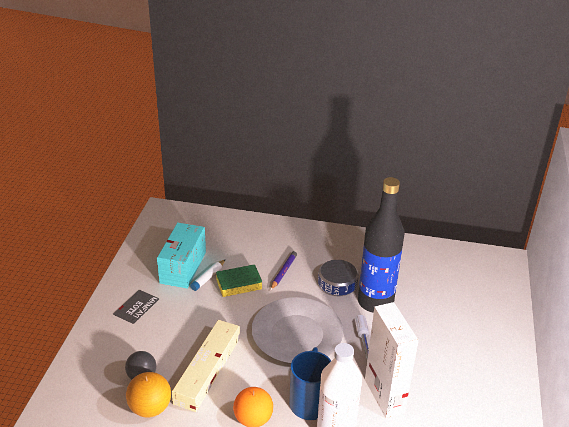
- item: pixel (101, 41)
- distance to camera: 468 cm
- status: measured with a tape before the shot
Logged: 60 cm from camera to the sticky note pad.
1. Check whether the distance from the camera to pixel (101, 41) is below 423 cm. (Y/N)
N
